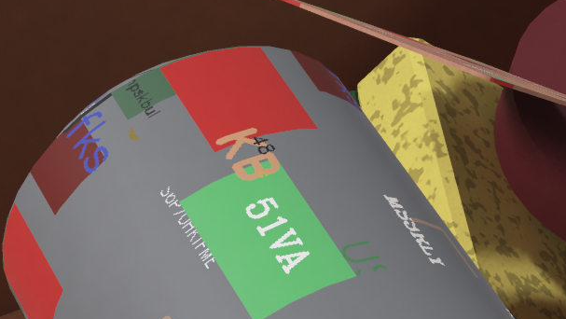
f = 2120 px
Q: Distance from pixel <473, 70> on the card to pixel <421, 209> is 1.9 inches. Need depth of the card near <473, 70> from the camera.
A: 17.6 inches.
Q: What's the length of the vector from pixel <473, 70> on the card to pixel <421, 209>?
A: 1.9 inches.
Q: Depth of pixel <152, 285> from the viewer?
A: 15.4 inches.
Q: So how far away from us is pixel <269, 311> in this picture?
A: 14.9 inches.
